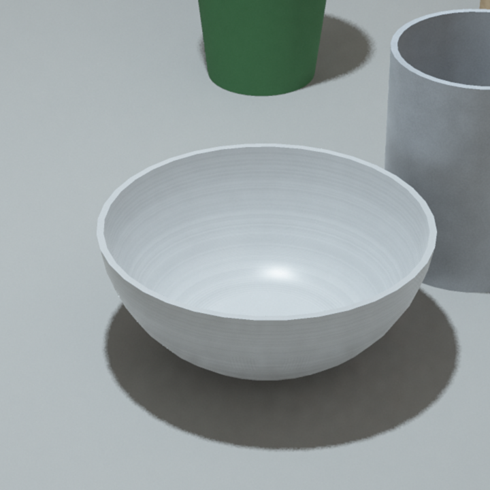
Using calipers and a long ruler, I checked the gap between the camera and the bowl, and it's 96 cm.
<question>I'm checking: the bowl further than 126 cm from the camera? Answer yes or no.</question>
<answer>no</answer>
